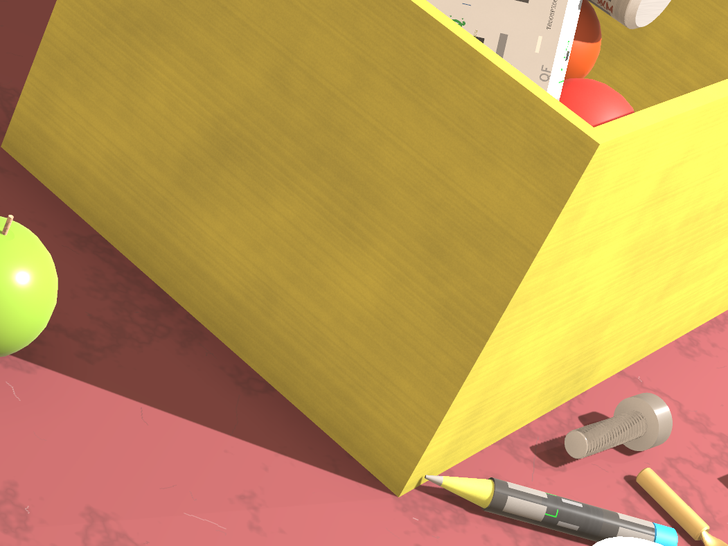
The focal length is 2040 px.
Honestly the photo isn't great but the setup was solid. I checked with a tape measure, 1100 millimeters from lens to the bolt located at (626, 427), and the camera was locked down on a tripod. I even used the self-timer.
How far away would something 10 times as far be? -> 11000 millimeters
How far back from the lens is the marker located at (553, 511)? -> 1024 millimeters
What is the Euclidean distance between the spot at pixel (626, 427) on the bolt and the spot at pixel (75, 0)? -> 370 millimeters
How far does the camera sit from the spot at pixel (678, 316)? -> 1211 millimeters
